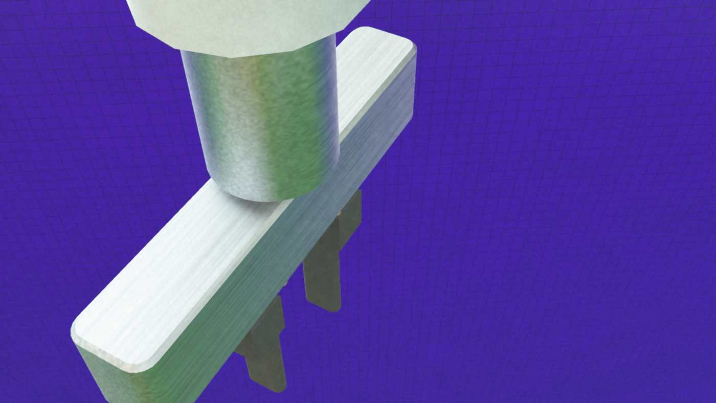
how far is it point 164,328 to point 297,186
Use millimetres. 52 mm.
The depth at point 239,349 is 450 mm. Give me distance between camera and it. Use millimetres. 450 mm.
